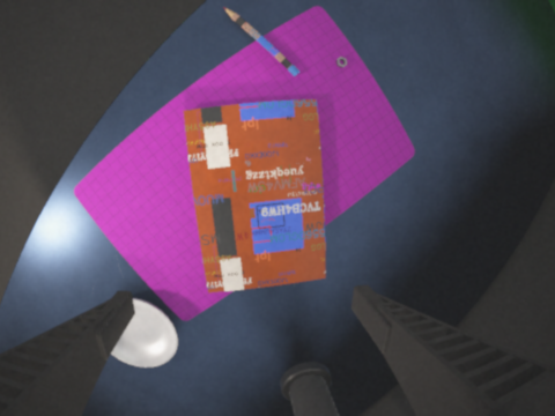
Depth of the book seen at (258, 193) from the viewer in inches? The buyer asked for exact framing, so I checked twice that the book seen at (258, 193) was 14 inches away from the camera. 14 inches
